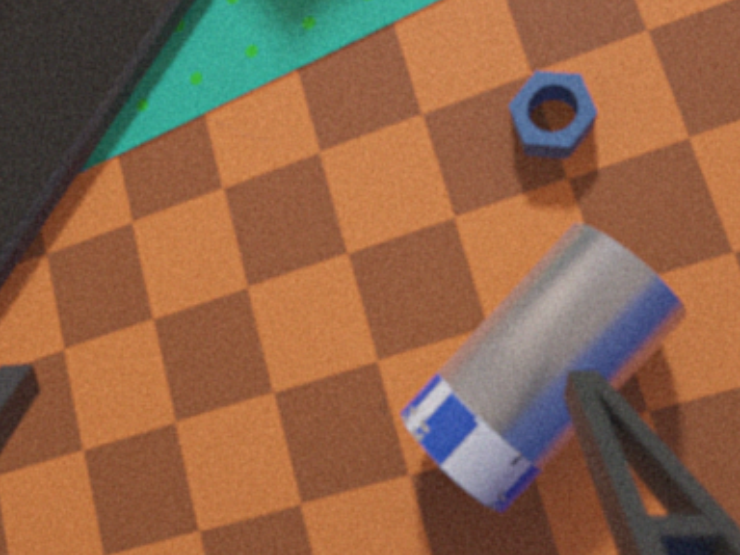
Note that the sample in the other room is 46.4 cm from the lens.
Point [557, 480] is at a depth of 16.7 cm.
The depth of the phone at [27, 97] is 21.6 cm.
